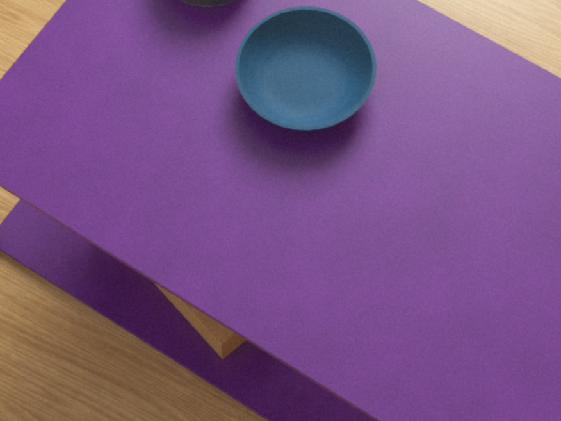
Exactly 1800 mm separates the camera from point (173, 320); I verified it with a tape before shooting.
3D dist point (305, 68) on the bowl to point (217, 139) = 127 mm
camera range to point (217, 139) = 1614 mm
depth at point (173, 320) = 1800 mm
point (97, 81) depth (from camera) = 1644 mm
